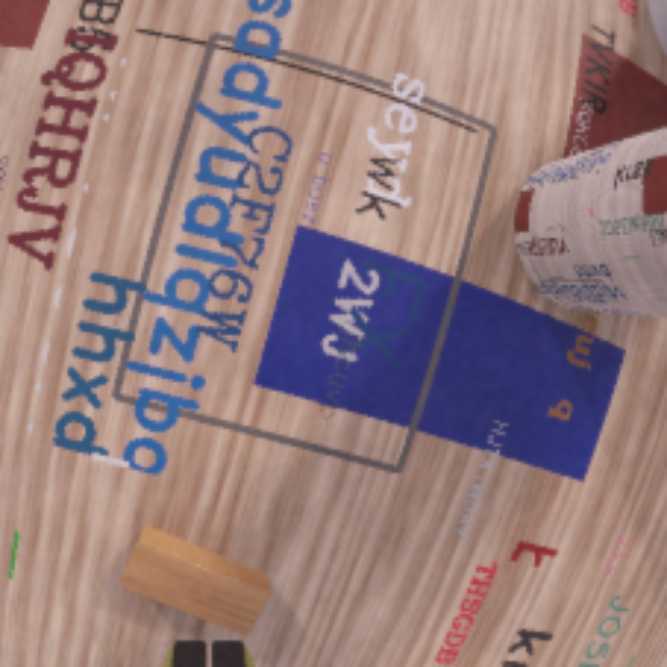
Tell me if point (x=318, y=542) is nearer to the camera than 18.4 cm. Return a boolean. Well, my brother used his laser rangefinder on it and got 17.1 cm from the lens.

True.

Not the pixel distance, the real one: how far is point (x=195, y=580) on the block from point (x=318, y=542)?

3.9 cm.

